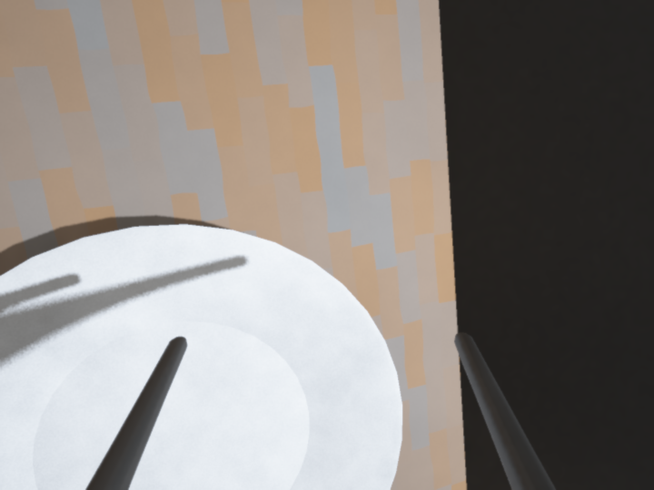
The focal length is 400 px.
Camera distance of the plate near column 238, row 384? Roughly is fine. 21 cm.
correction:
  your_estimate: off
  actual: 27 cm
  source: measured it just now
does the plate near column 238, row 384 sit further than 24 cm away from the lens Yes.
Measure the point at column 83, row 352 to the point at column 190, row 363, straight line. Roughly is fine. 6 cm.
